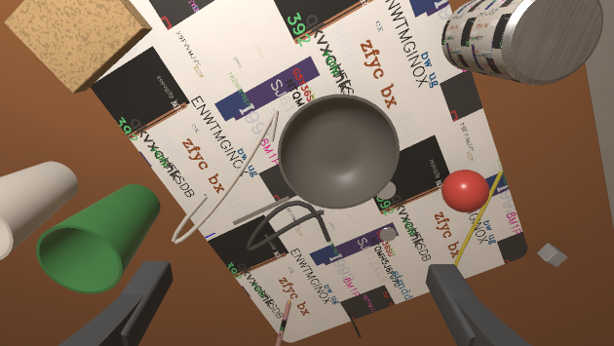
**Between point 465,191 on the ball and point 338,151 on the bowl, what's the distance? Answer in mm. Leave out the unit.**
143

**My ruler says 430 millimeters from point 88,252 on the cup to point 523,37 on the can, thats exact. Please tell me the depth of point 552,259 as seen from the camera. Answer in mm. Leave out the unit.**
401

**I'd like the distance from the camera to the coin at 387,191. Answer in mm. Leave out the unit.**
385

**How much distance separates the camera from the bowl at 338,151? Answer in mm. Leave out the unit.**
364

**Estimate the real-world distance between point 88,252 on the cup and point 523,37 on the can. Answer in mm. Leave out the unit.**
430

